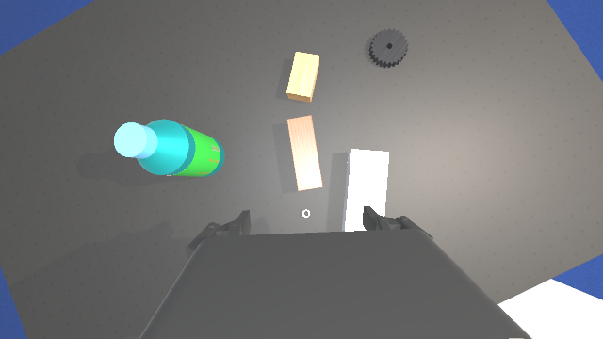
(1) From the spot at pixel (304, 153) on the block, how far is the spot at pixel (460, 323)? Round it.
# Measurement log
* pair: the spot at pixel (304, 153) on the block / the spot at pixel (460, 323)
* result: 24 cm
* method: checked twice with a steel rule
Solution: 24 cm.
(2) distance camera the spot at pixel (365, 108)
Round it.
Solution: About 32 cm.
